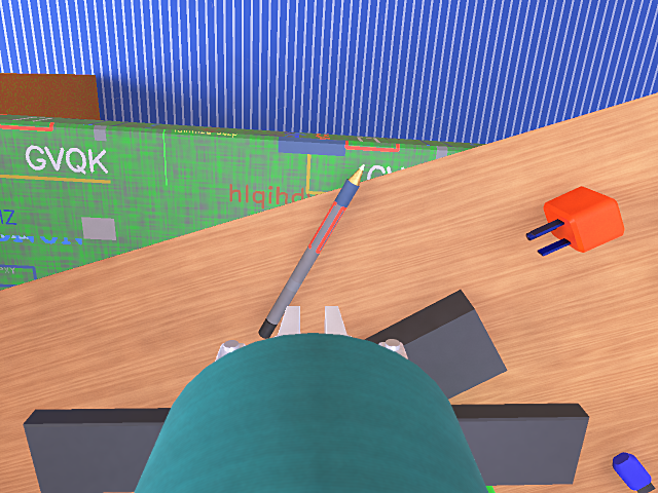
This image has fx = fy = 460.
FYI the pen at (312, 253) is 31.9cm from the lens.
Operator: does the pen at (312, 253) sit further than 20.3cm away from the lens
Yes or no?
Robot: yes
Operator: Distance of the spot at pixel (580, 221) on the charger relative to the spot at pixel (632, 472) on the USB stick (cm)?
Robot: 26.2cm
